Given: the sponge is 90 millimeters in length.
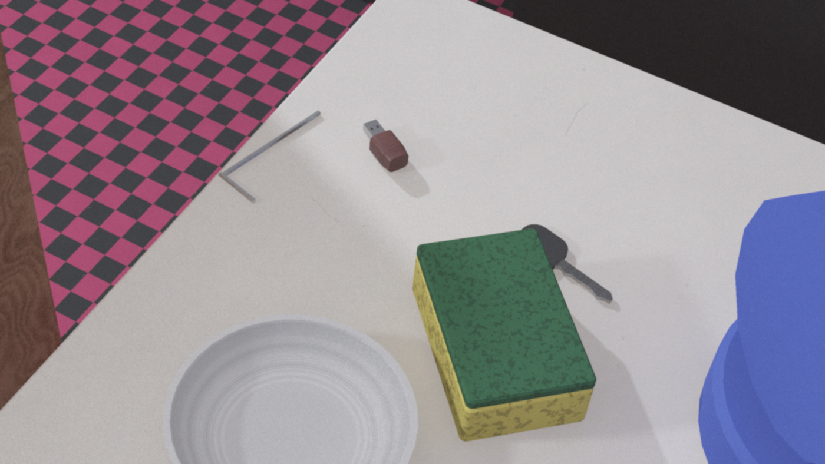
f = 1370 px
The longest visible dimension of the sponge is 90 millimeters.
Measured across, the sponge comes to 61 millimeters.
